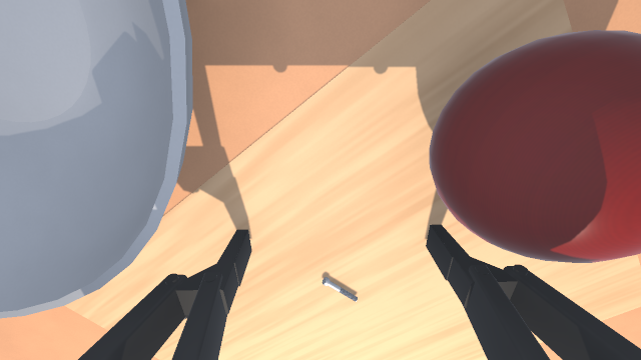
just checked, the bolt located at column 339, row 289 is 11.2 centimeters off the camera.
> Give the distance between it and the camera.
Using the given value, 11.2 centimeters.
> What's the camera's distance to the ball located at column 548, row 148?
That's 4.1 centimeters.
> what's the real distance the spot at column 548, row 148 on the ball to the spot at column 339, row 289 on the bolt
9.3 centimeters
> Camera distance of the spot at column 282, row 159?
8.8 centimeters.
